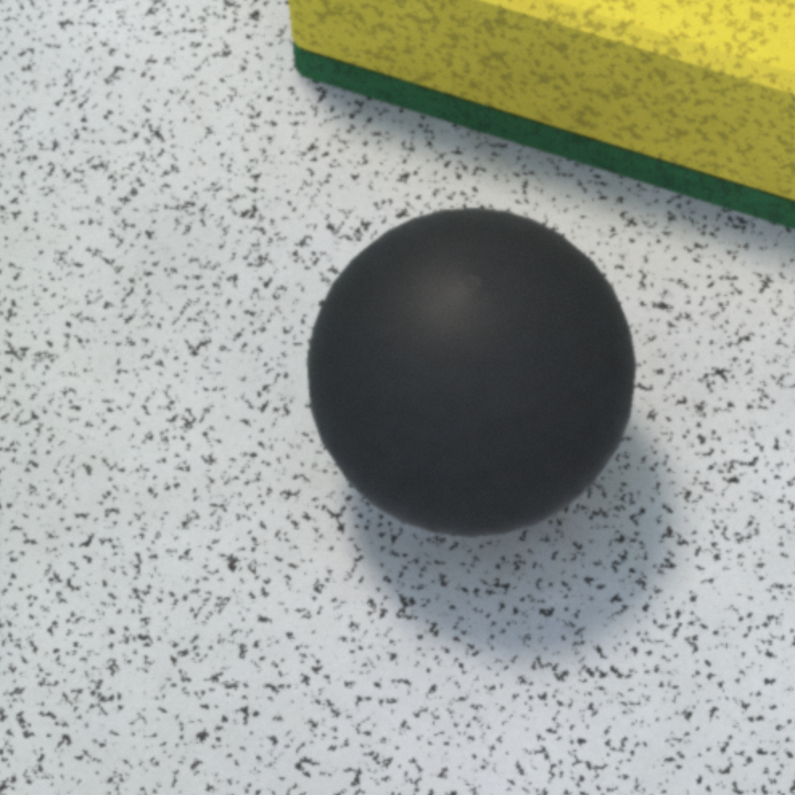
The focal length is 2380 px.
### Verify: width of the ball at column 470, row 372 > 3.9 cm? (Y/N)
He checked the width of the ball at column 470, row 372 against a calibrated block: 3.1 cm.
N

